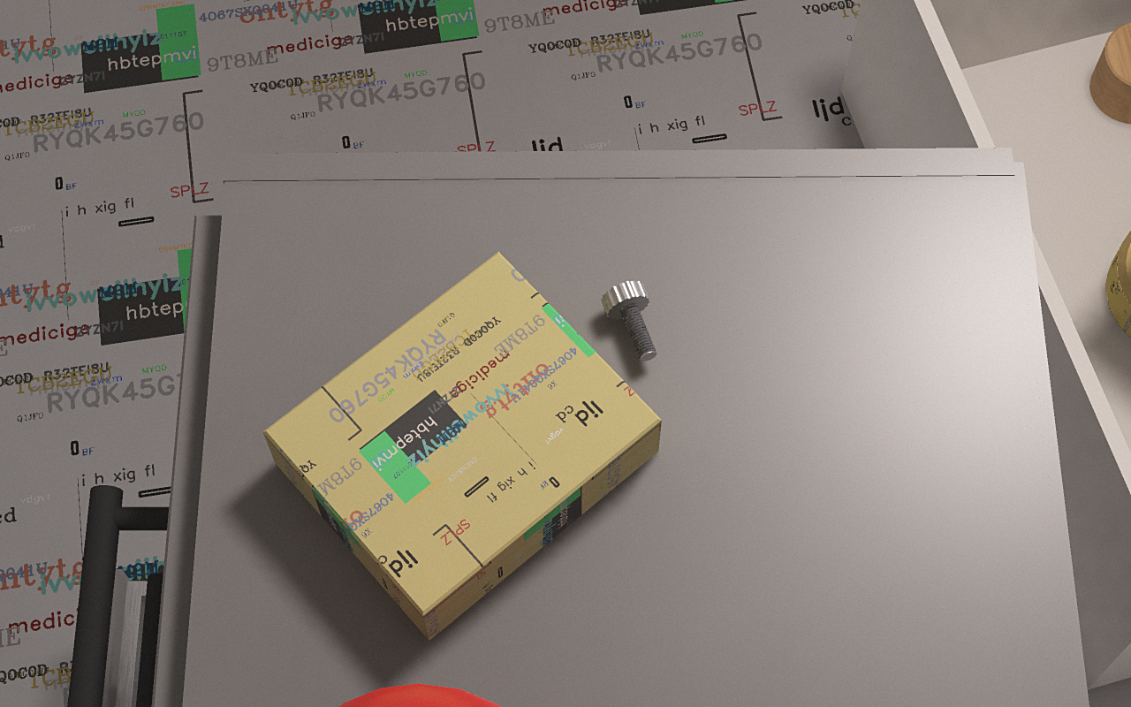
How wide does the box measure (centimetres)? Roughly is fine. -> 9
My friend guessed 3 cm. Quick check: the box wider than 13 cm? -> No.
